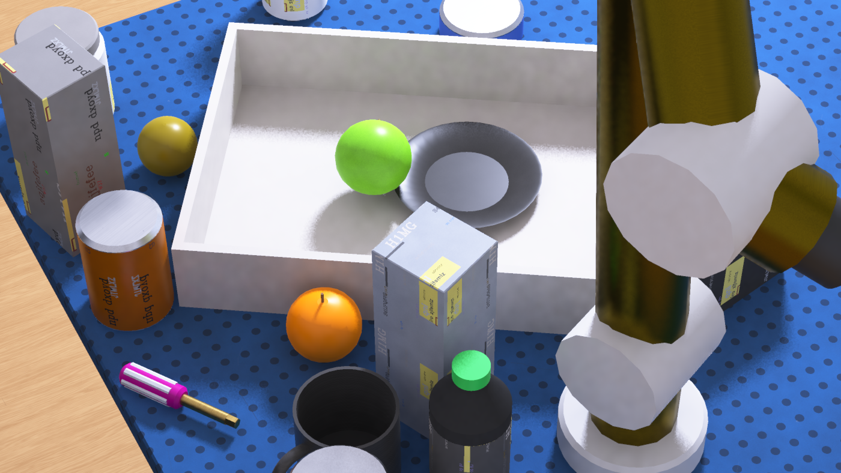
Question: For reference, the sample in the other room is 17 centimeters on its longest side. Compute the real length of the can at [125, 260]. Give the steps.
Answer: Distance: about 172.1 cm
Edge pixels: (113, 190), (139, 330)
Size in pixels = sqrt((139 - 113)^2 + (330 - 190)^2) = 142 px
Focal length: about 1980 px
Real size = distance * size in pixels / focal length = 172.1 * 142 / 1980 = 12.3 cm
